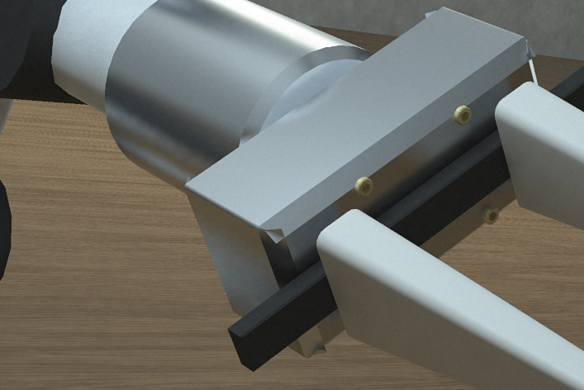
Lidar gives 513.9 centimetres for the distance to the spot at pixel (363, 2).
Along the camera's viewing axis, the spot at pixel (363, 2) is 513.9 centimetres out.
